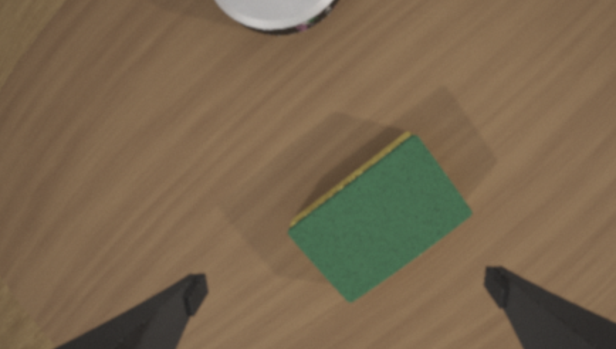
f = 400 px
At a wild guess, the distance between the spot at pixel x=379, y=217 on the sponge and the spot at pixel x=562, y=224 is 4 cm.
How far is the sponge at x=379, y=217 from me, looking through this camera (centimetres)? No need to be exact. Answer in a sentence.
The distance between the lens and the sponge at x=379, y=217 is 24 cm.
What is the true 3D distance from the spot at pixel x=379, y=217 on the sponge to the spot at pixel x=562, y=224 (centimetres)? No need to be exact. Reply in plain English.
Straight-line distance, the spot at pixel x=379, y=217 on the sponge to the spot at pixel x=562, y=224: 15 cm.
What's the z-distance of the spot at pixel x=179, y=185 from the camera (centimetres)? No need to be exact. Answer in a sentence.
The camera sees the spot at pixel x=179, y=185 at a depth of 27 cm.
